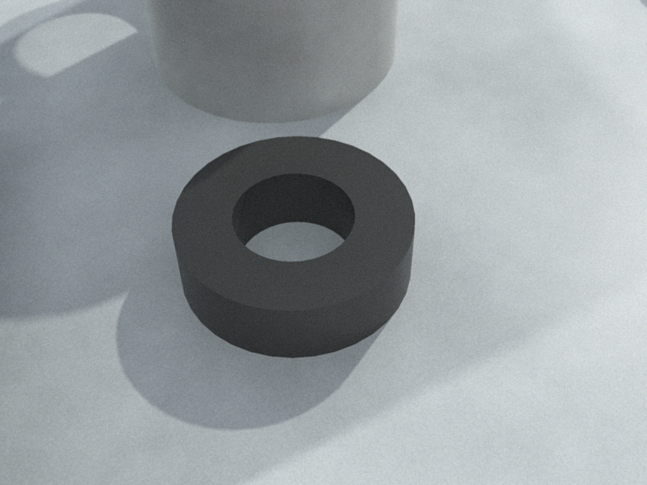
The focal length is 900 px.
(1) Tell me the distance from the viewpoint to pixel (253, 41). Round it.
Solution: About 27 cm.
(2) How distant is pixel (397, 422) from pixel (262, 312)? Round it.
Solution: approx 4 cm
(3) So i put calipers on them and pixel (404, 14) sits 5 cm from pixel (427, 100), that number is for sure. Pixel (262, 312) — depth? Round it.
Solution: Depth: 21 cm.
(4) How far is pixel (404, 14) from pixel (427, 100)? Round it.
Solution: It comes to 5 cm.
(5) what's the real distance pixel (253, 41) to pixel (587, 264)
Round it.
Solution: 12 cm
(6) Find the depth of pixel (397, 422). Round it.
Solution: It's 21 cm away.
